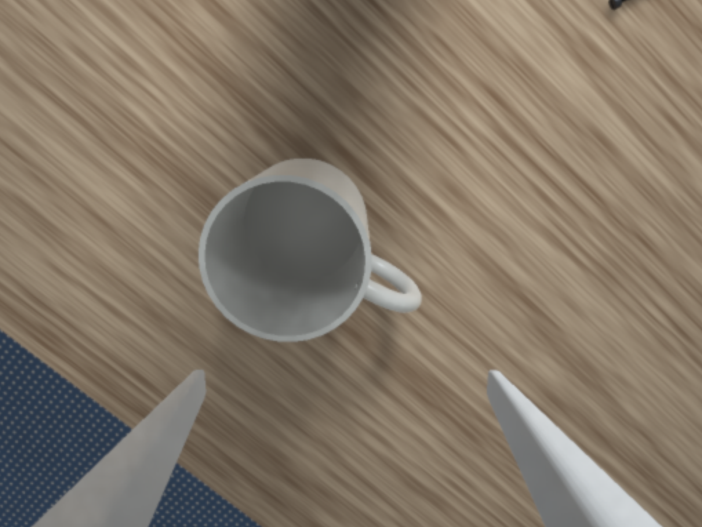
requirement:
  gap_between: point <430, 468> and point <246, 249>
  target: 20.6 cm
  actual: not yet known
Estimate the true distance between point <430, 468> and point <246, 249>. 21.2 cm
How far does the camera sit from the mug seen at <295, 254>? 31.8 cm
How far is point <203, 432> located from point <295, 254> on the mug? 15.5 cm
